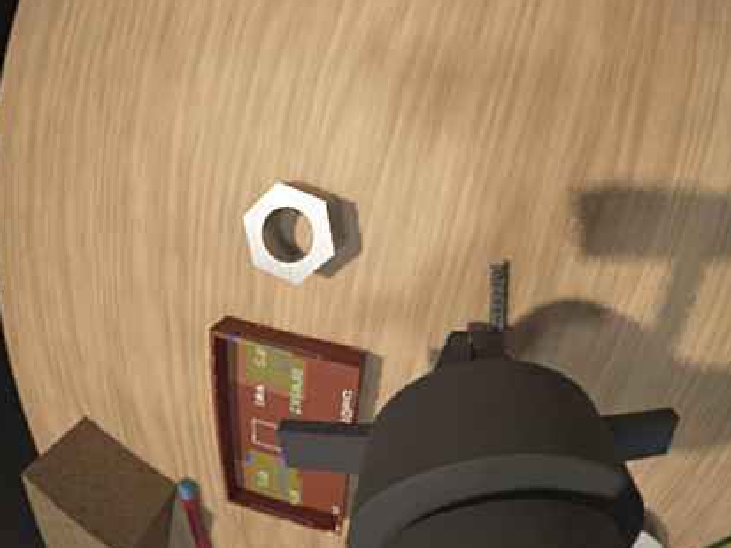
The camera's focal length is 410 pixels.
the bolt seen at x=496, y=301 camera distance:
14.6 centimetres
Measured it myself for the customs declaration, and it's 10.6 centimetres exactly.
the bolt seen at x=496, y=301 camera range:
10.6 centimetres
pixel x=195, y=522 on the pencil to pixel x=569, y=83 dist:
23.1 centimetres
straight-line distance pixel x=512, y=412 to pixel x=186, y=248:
11.5 centimetres
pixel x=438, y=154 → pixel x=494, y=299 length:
4.2 centimetres
